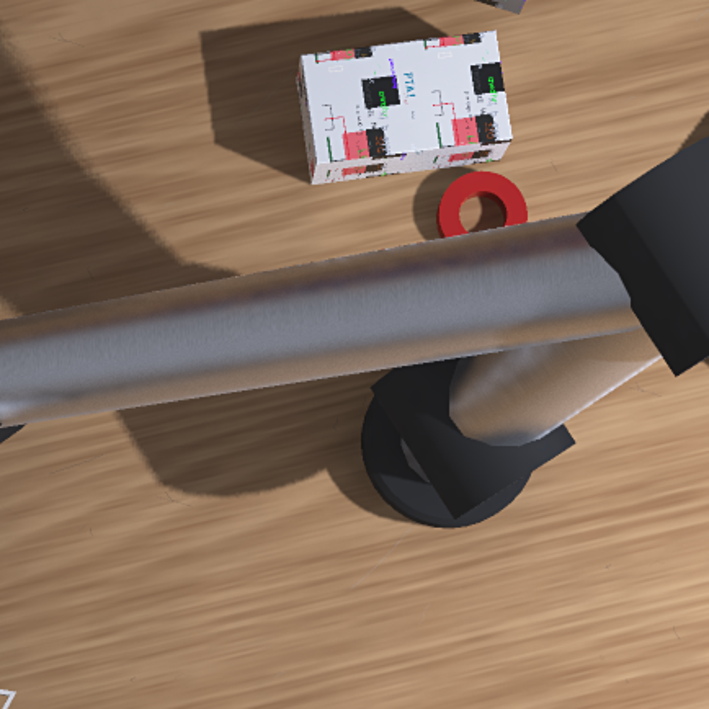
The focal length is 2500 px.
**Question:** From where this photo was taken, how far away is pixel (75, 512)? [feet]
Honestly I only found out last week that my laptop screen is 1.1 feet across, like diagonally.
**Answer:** Depth: 5.4 feet.

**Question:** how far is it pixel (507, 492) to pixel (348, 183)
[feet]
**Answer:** The distance is about 0.8 feet.

